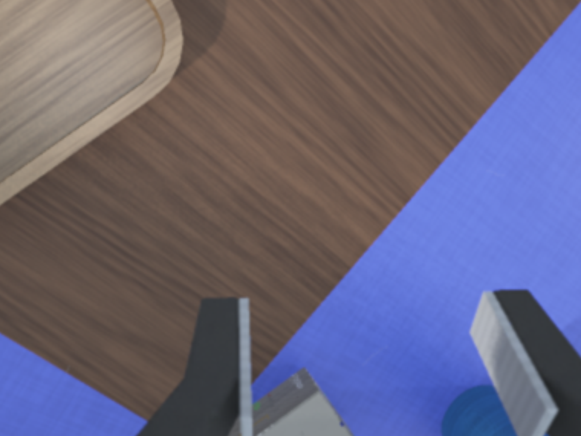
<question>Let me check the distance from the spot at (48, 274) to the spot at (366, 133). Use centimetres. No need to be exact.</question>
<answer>16 cm.</answer>
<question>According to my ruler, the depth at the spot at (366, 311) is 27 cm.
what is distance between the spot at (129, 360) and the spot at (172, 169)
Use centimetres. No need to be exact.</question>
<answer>9 cm.</answer>
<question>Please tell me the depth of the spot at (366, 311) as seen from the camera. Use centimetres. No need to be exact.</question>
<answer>27 cm.</answer>
